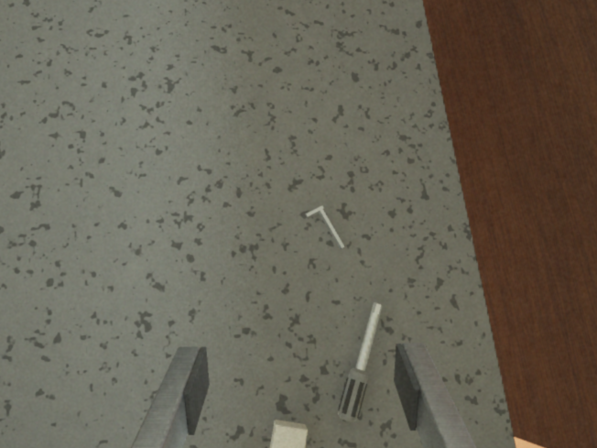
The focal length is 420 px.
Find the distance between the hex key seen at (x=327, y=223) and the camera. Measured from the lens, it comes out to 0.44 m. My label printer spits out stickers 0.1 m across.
That's given as 0.44 m.
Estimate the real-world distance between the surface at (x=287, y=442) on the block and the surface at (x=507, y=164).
It comes to 0.85 m.
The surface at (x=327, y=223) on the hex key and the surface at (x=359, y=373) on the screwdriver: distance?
I get 0.15 m.
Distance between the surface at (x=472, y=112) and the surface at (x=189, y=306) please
I get 0.97 m.
